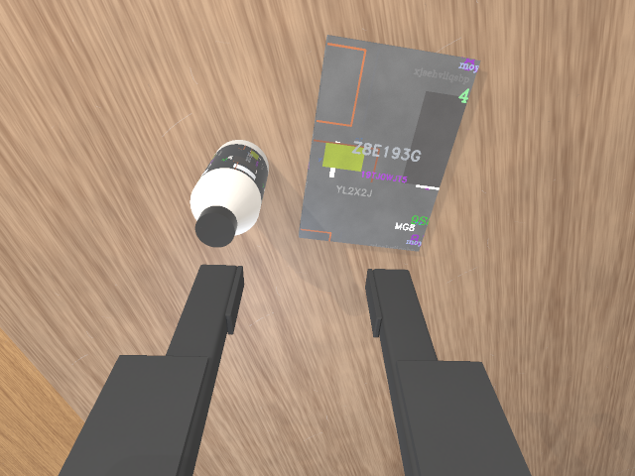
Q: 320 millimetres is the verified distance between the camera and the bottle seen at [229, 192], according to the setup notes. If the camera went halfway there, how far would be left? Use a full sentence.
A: That comes to 160 millimetres.
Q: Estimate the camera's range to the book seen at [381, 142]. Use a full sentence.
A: Seen from the camera, the book seen at [381, 142] lies at a depth of 406 millimetres.
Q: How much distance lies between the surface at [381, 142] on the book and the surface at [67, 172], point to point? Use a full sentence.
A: The segment joining the surface at [381, 142] on the book and the surface at [67, 172] has a length of 337 millimetres.
